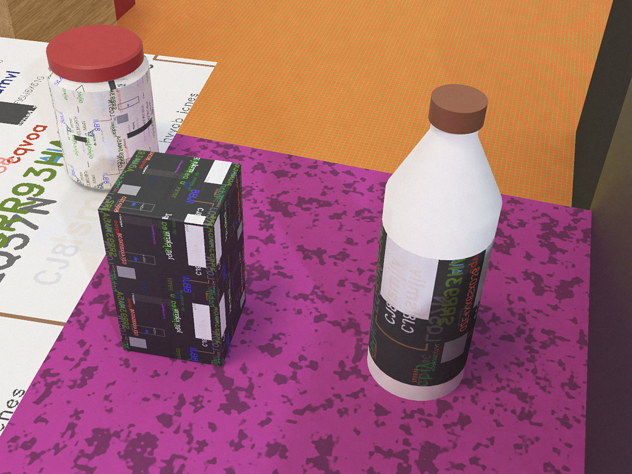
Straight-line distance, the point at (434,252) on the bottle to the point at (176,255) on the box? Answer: Roughly 15.7 cm.
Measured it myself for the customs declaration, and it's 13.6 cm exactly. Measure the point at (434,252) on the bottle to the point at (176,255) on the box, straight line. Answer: Using the given value, 13.6 cm.
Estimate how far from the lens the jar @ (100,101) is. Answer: It's 55.2 cm away.
